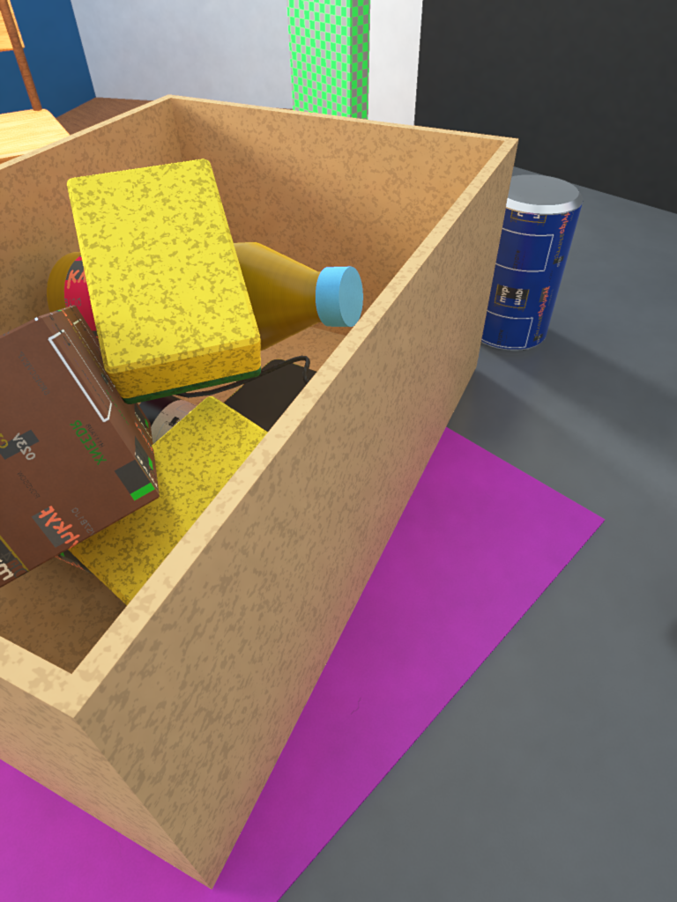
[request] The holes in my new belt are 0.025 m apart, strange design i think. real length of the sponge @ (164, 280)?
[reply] 0.102 m
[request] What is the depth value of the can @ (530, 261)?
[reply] 0.438 m
